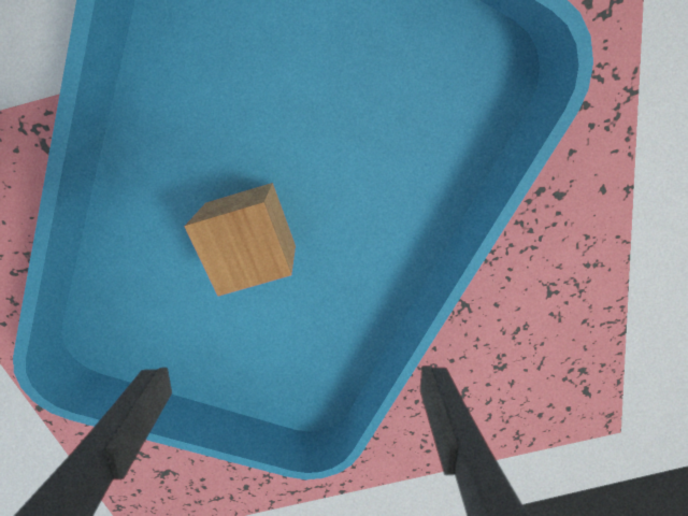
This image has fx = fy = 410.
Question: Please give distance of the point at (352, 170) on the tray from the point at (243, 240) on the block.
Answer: 7 centimetres

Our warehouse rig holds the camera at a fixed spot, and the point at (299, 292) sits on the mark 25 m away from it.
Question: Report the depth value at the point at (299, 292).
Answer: It looks closer to 25 centimetres, so I'd double-check that 25 m.

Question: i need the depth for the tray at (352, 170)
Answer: 22 centimetres

